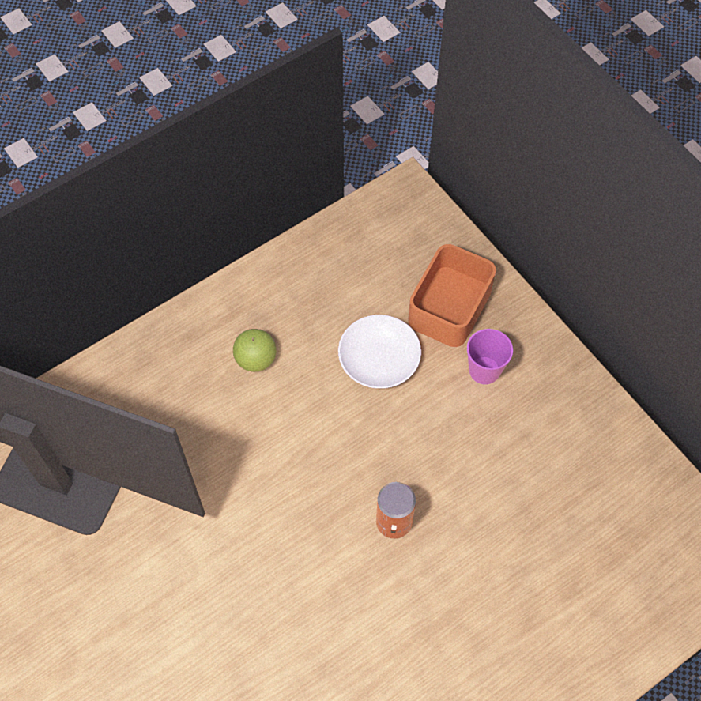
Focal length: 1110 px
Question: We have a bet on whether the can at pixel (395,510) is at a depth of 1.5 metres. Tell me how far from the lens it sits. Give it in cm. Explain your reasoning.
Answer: Physical size ≈ 6.2 cm
Endpoints: (377, 509), (413, 511)
Size in the image = √((413 - 377)² + (511 - 509)²) = 36 px
Distance = focal length · physical size / size in the image = 1110 · 6.2 / 36 = 191.2 cm
